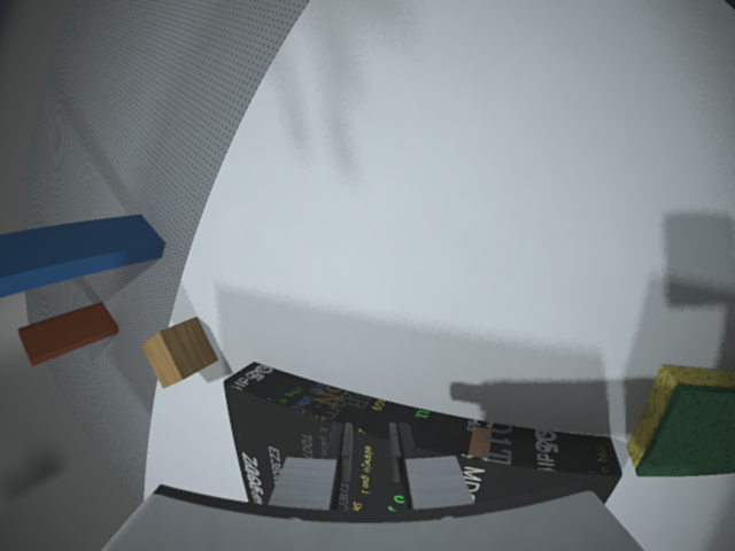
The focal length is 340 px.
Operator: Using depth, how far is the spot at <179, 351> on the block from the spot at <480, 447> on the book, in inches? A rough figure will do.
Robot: approx. 8in
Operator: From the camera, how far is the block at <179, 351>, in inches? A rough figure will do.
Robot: approx. 8in
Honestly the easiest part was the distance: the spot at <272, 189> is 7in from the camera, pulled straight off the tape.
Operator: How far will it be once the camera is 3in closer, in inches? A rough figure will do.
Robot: 4in
